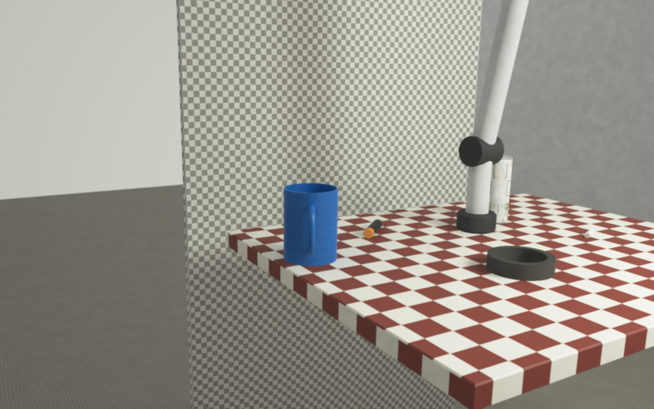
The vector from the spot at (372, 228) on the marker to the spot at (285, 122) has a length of 394 mm.
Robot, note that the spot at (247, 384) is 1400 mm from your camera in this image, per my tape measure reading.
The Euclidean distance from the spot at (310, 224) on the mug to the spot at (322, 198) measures 50 mm.
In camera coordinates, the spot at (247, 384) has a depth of 1400 mm.
